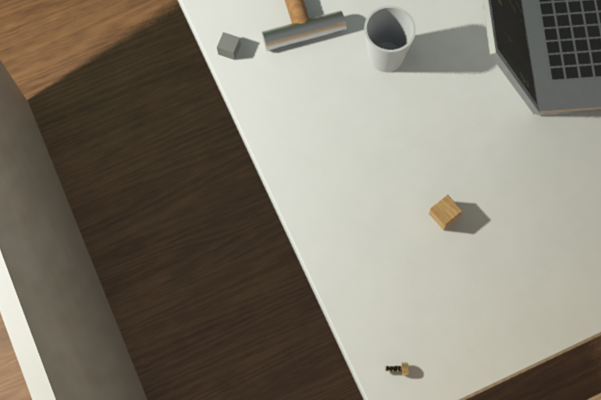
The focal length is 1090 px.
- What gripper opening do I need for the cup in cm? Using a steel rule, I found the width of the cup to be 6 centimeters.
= 6
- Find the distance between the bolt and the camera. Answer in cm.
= 125
